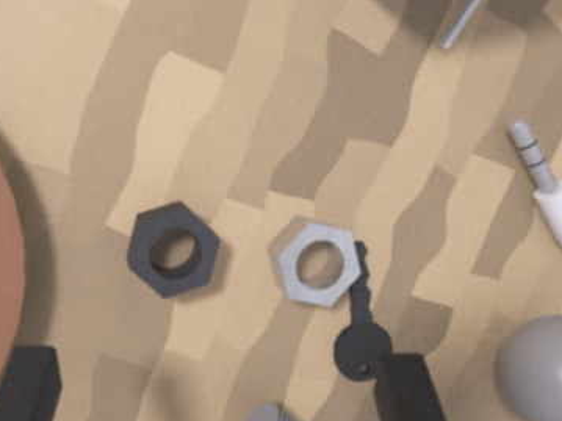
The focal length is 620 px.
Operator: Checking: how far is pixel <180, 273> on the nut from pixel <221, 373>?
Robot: 4.3cm
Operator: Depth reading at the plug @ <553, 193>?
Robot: 23.3cm
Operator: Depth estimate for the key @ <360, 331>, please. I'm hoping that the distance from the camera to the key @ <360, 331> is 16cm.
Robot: 22.4cm
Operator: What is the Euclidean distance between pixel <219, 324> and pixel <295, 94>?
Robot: 8.2cm
